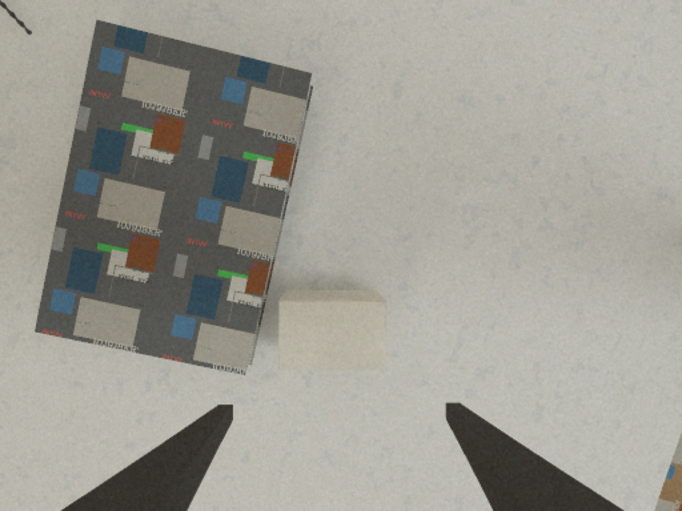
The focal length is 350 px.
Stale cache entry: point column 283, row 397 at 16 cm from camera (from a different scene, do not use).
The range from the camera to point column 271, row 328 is 24.6 cm.
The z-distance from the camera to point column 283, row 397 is 24.9 cm.
